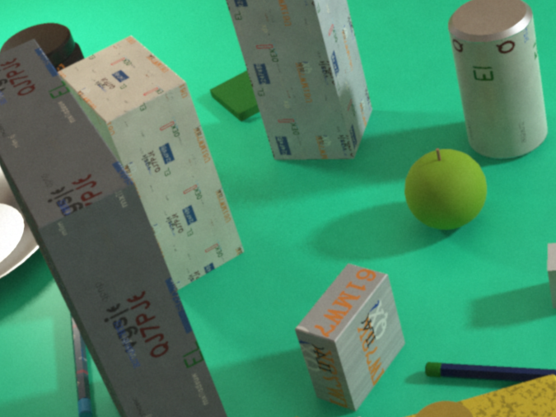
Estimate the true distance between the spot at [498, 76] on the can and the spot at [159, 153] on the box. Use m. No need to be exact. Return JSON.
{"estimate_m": 0.27}

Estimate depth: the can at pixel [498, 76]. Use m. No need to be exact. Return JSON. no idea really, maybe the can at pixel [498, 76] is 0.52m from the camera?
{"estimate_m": 0.95}

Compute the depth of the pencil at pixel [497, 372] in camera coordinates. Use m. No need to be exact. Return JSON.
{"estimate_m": 0.82}

